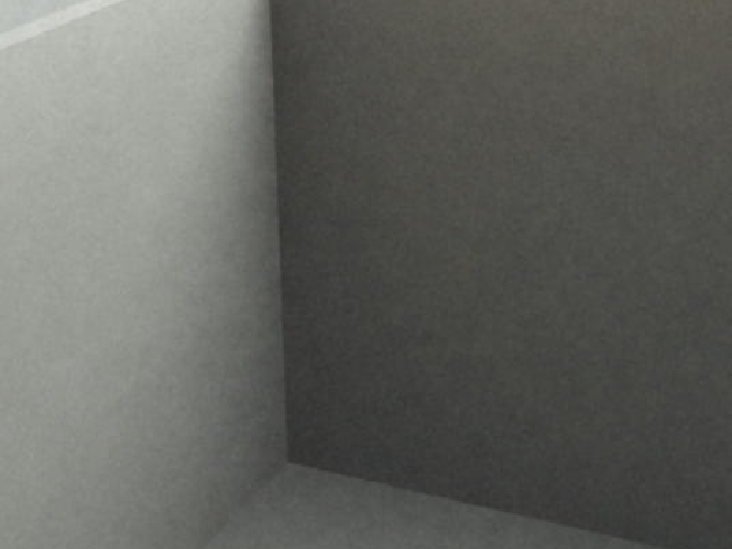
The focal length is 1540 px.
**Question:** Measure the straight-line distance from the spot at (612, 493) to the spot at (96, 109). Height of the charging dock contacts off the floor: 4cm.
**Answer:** about 24.6cm

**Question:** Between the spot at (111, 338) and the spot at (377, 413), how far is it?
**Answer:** about 14.7cm

